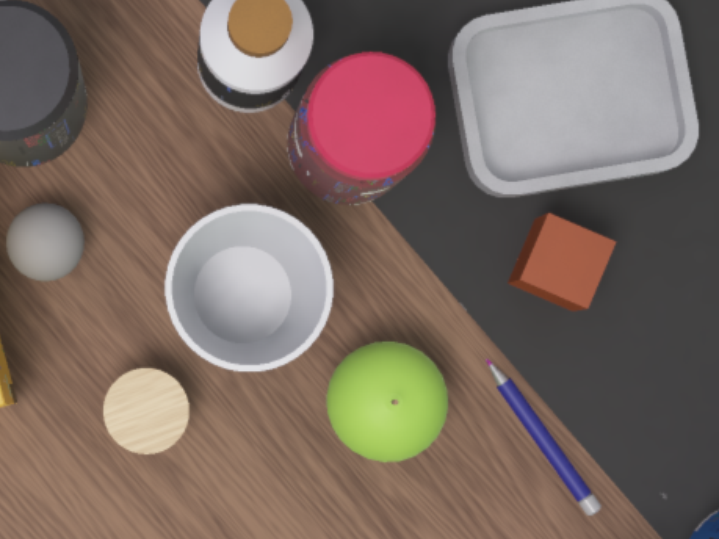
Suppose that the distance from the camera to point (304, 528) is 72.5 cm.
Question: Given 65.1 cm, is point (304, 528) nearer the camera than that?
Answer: Nope.

